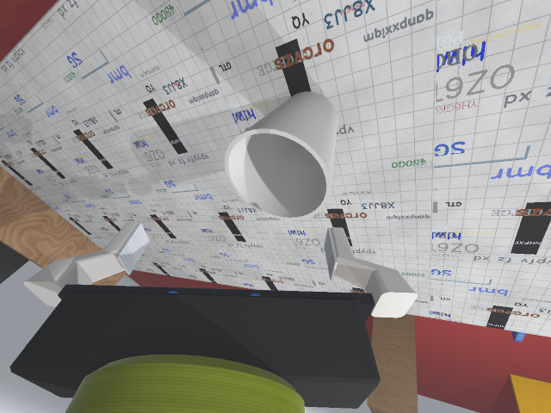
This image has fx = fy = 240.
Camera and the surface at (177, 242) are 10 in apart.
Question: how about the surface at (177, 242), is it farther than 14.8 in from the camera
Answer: no

